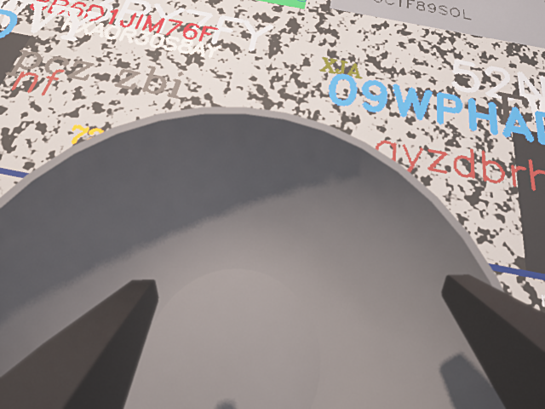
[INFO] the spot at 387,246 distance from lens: 12.2 cm
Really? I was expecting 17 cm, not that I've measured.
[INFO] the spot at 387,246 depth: 12.2 cm
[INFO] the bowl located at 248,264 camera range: 13.8 cm
